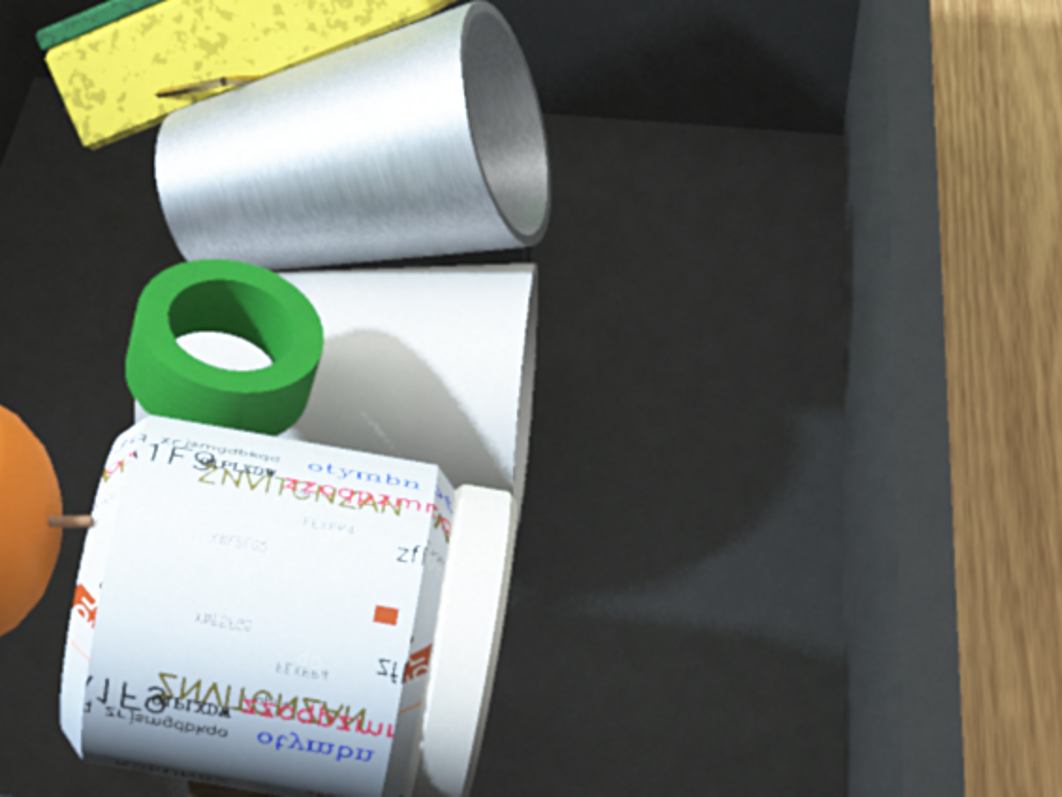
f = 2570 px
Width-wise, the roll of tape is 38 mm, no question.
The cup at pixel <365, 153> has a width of 47 mm.
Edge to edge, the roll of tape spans 38 mm.
